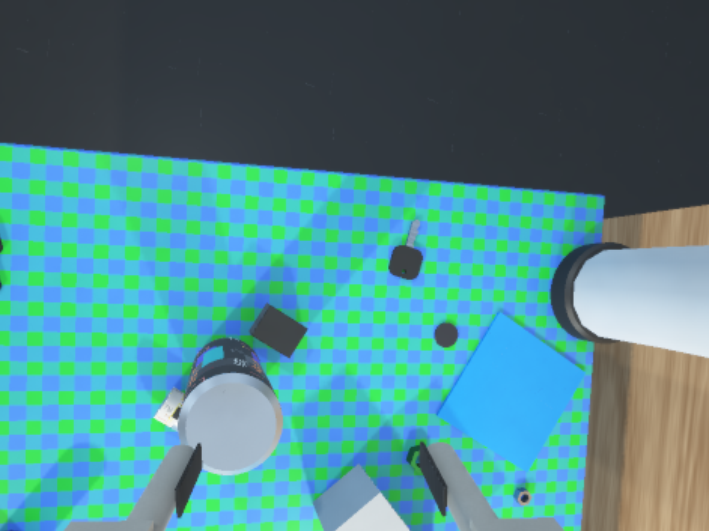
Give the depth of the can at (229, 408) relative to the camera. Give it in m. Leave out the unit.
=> 0.216
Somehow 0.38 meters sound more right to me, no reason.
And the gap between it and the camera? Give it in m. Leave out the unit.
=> 0.216
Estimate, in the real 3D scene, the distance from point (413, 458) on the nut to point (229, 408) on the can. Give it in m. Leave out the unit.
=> 0.217
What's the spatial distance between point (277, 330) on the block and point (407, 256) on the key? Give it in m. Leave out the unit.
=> 0.127
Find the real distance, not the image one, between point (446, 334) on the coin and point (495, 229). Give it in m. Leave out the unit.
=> 0.102
